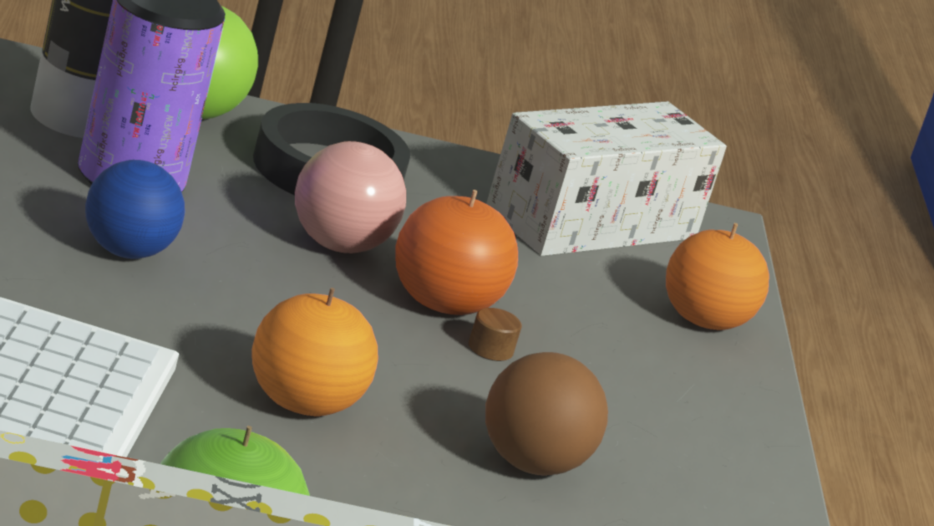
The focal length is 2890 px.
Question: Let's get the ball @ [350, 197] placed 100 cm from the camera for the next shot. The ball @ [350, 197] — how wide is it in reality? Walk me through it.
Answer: Depth ≈ 171.8 cm
Opposite edges: (311, 158), (389, 236)
Size in pixels = √((389 - 311)² + (236 - 158)²) = 110 px
Physical size = depth · size in pixels / focal length = 171.8 · 110 / 2890 = 6.5 cm
